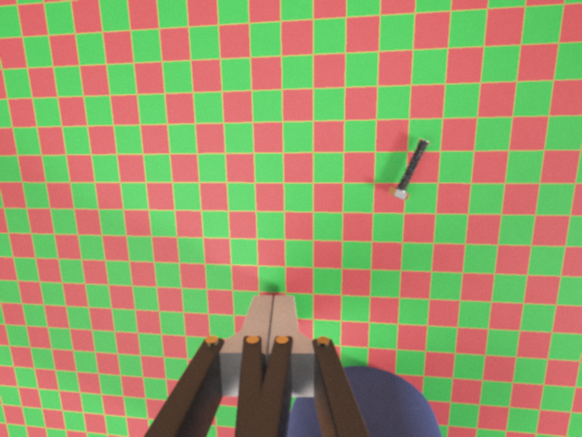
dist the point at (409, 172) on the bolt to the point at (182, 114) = 0.104 meters
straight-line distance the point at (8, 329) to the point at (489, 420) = 0.262 meters
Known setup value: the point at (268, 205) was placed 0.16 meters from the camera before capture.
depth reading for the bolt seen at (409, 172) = 0.143 meters
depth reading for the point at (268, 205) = 0.16 meters
